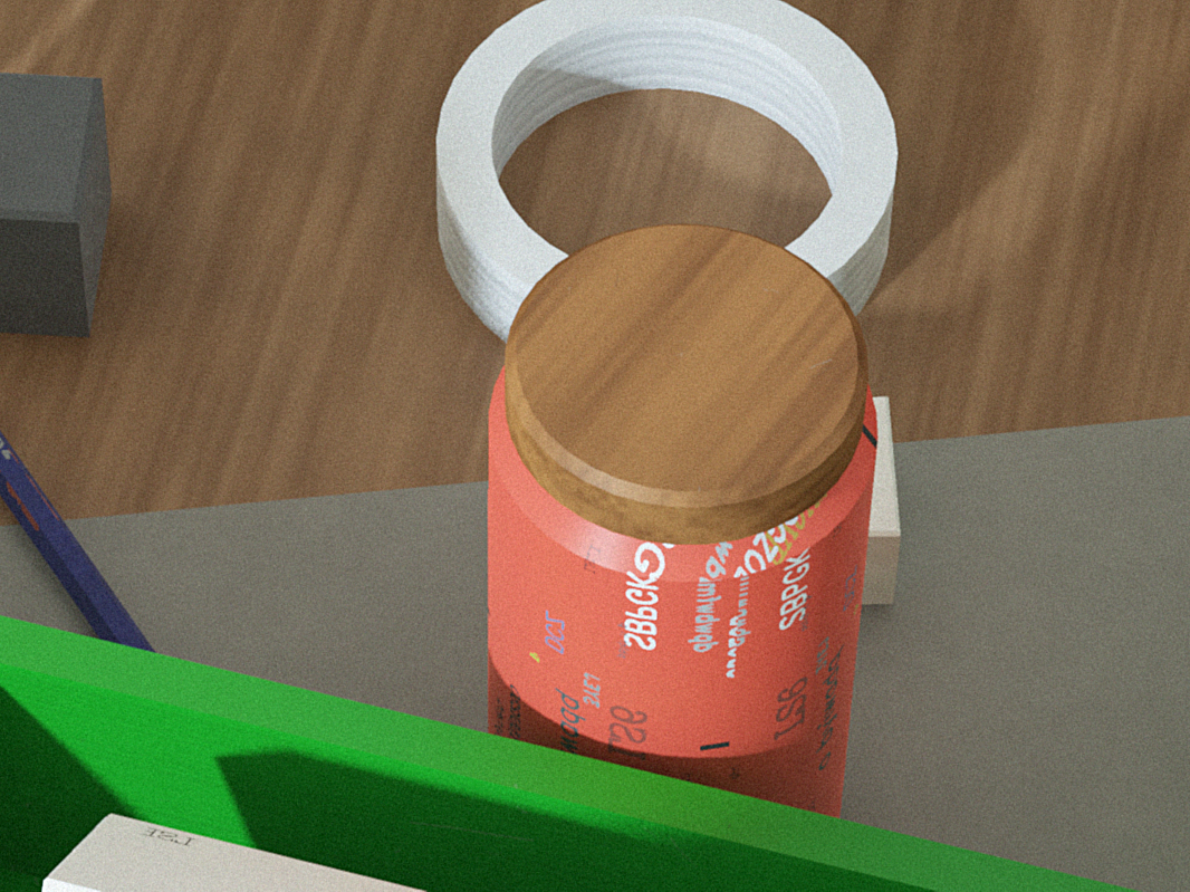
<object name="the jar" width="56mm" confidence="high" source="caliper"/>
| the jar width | 56mm. |
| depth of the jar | 725mm. |
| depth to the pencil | 859mm. |
